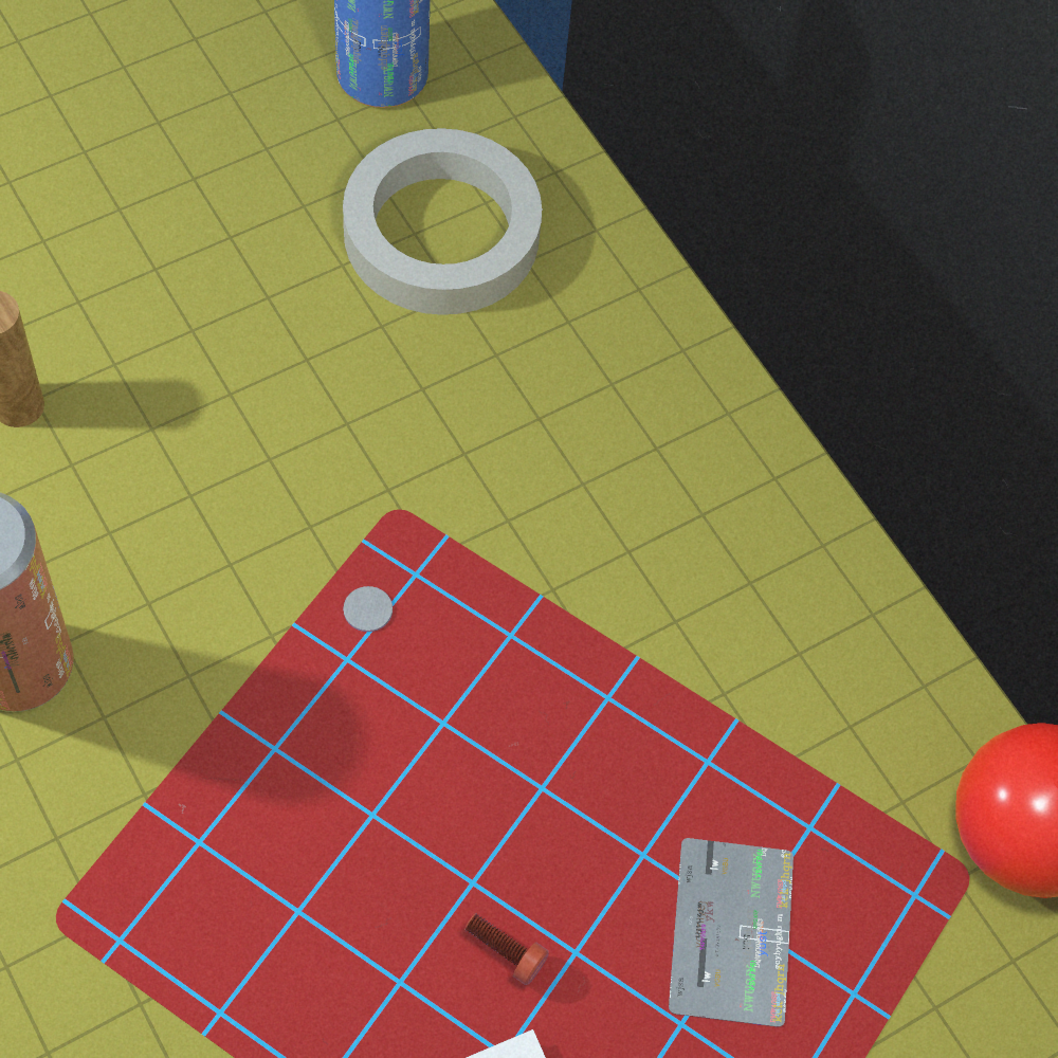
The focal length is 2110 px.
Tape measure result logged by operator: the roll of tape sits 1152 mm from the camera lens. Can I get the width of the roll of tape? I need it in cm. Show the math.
Depth: about 115.2 cm (as stated)
Edges: (344, 222), (540, 222)
Apparent size = 540 - 344 = 196 px
Physical size = depth * apparent size / focal length = 115.2 * 196 / 2110 = 10.7 cm
